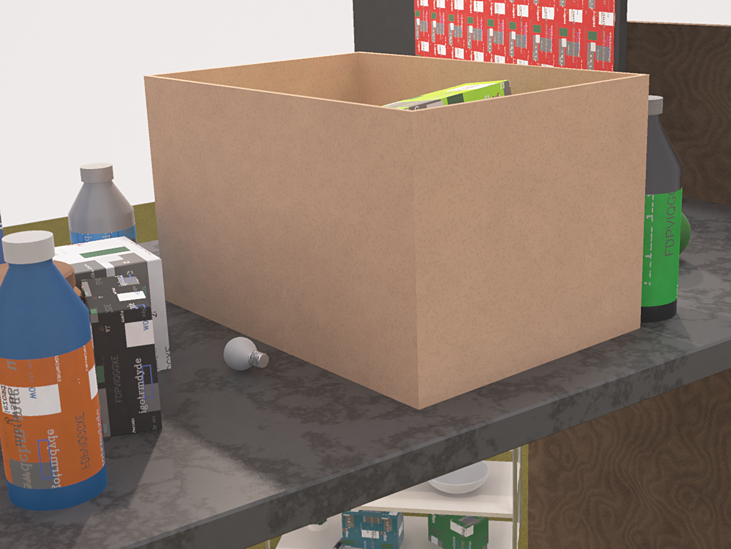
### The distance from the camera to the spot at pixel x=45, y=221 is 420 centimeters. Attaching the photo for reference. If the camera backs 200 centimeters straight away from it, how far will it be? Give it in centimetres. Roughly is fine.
It works out to 620 centimeters.

